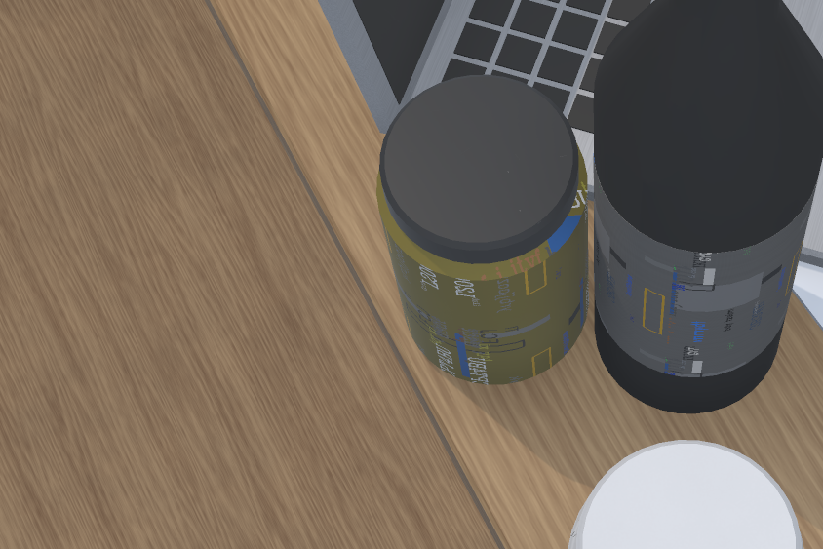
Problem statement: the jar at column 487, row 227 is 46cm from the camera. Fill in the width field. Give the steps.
Distance from the camera ~ 46.0 cm (your figure)
Endpoints: (385, 231), (587, 228)
Apparent size = sqrt((587 - 385)**2 + (231 - 228)**2) = 202 px
Focal length ~ 1810 px
True size = distance from the camera * apparent size / focal length = 46.0 * 202 / 1810 = 5.1 cm
